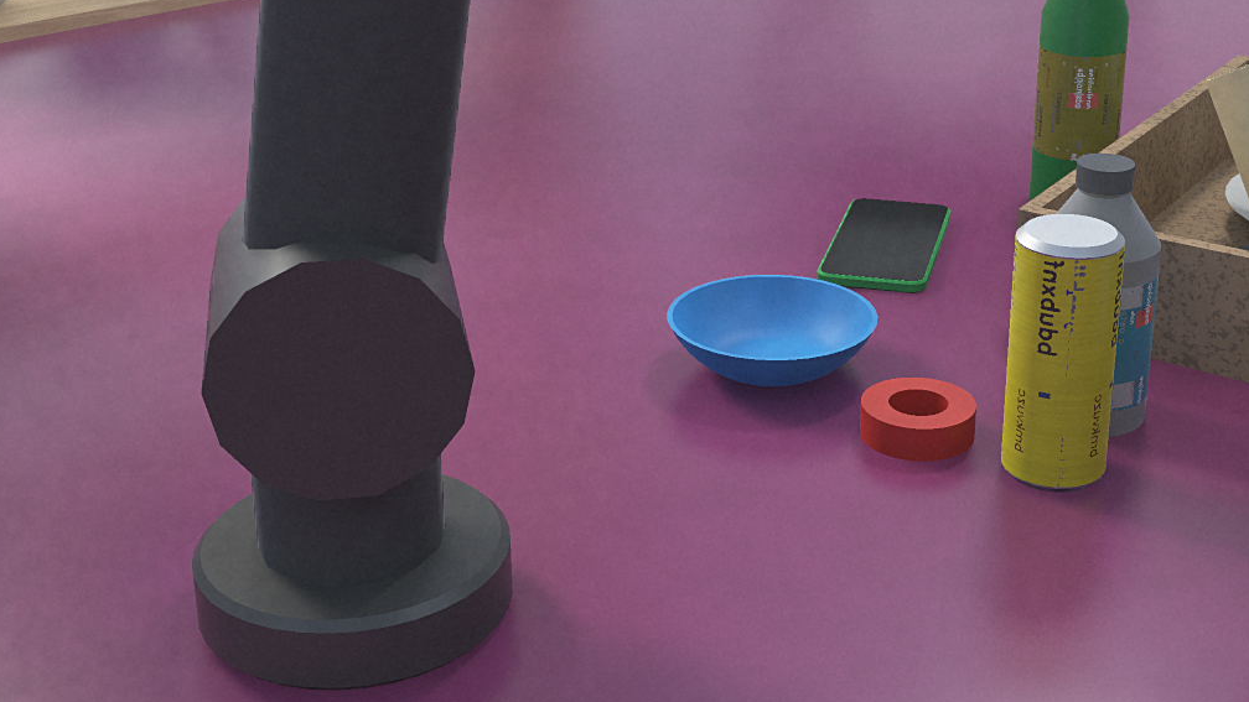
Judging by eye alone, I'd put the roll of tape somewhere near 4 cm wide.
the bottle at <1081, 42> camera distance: 126 cm.
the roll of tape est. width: 6 cm.
